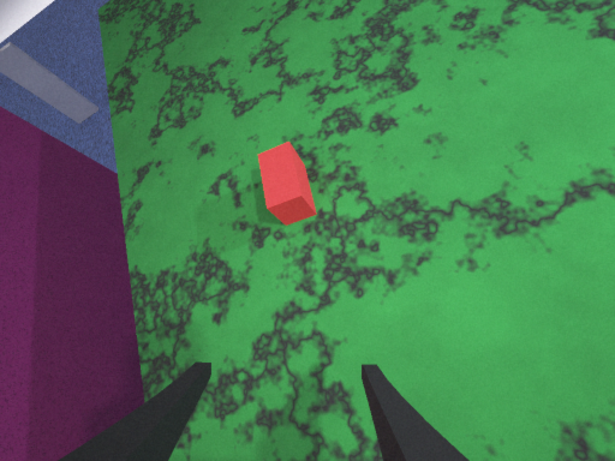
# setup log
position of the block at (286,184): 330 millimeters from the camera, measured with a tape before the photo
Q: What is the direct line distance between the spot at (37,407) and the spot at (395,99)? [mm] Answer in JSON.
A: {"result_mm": 860}
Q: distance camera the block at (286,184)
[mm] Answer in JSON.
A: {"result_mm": 330}
